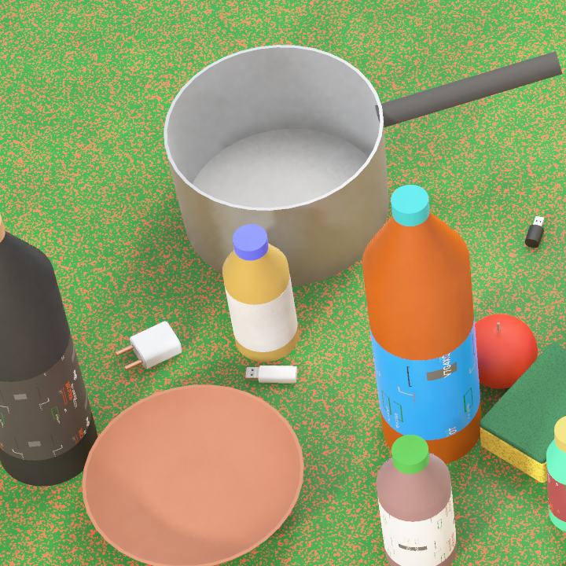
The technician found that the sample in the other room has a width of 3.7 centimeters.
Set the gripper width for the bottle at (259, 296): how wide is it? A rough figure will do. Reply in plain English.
The width of the bottle at (259, 296) is 6 centimeters.
